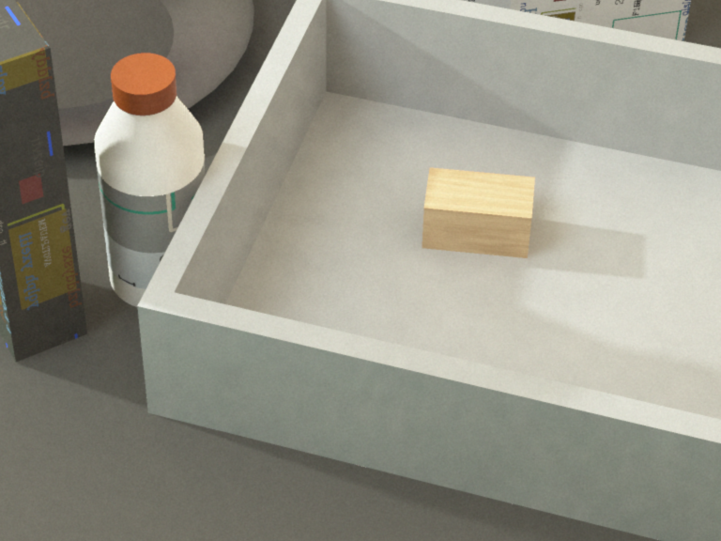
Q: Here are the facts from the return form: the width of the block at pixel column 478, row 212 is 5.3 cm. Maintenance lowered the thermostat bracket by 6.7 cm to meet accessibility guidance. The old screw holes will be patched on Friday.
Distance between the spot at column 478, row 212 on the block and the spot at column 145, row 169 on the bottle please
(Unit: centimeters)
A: From the spot at column 478, row 212 on the block to the spot at column 145, row 169 on the bottle it is 17.7 cm.
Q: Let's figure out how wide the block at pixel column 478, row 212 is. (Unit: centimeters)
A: The block at pixel column 478, row 212 has a width of 5.3 cm.
